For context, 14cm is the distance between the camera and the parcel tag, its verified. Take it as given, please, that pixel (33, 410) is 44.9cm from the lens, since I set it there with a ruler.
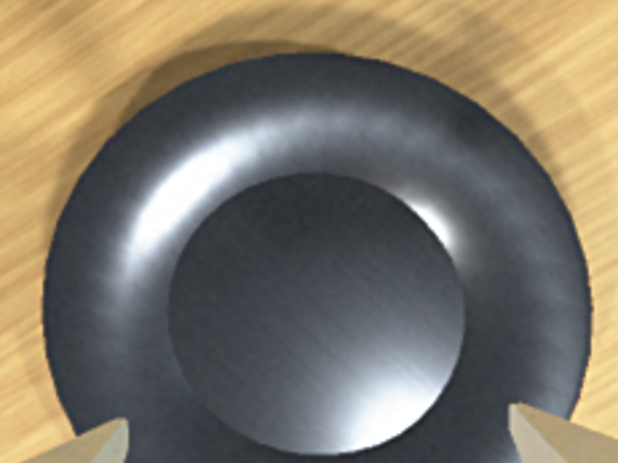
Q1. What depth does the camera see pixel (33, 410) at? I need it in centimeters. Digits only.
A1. 44.9

